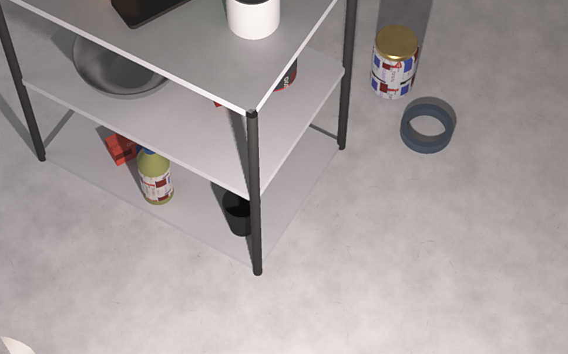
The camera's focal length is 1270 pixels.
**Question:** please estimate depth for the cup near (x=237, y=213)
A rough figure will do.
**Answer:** 2.3m

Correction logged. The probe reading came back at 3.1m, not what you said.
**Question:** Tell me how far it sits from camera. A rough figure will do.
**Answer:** 3.1m

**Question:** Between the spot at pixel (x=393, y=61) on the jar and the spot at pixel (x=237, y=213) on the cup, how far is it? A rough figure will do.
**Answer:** 0.5m

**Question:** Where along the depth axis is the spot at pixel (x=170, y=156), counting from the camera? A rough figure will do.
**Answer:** 2.8m

